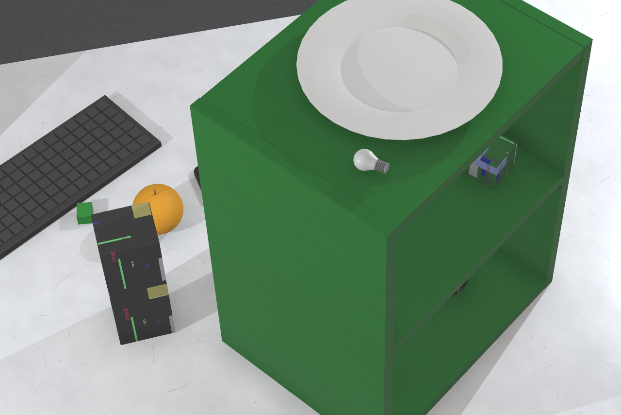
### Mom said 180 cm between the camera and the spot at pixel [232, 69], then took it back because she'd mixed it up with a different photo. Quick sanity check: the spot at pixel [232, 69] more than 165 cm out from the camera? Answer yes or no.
Yes.

